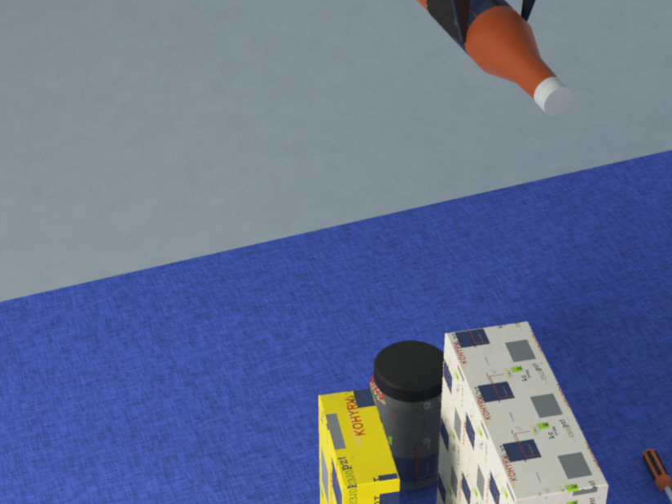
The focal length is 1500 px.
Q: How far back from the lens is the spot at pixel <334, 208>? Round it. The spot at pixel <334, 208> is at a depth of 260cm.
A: I'll go with the given 260cm.
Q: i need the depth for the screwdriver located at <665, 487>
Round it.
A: Depth: 102cm.
